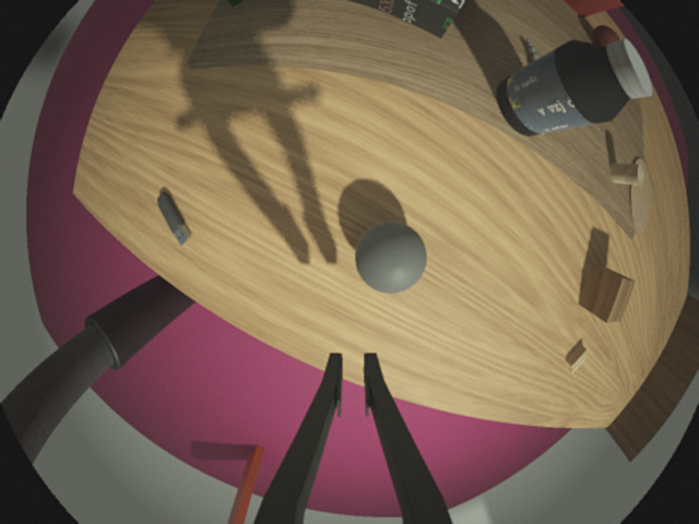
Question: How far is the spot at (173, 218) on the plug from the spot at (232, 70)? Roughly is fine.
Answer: ~0.12 m

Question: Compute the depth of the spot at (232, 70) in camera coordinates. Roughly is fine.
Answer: ~0.12 m

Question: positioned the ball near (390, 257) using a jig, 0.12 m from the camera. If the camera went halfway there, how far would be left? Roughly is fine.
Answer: 0.06 m

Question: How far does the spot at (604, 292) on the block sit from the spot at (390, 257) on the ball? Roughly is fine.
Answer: ~0.25 m

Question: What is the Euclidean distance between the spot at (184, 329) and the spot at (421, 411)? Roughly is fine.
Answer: ~1.7 m

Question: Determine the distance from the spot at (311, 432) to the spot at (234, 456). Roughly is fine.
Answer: ~2.94 m

